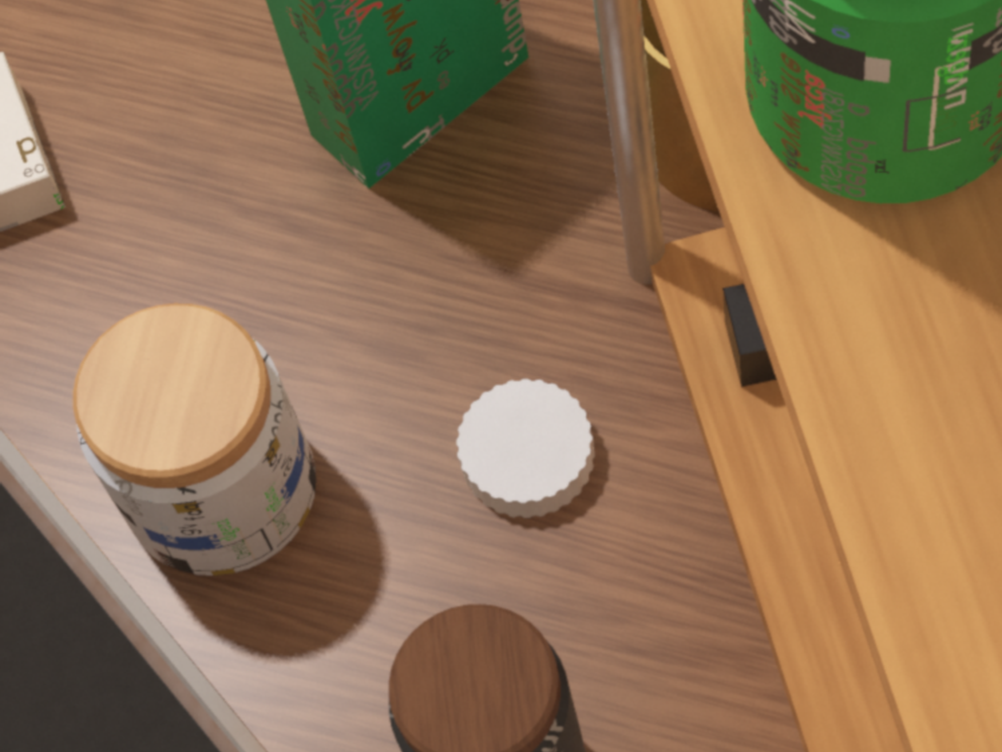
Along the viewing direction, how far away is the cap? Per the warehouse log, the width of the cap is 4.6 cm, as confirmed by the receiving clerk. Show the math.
Real span: about 4.6 cm (from the question)
Endpoints: (462, 470), (590, 427)
Apparent span = sqrt((590 - 462)^2 + (470 - 427)^2) = 135 px
Focal length: about 2540 px
Depth = focal length * real span / apparent span = 2540 * 4.6 / 135 = 86.5 cm
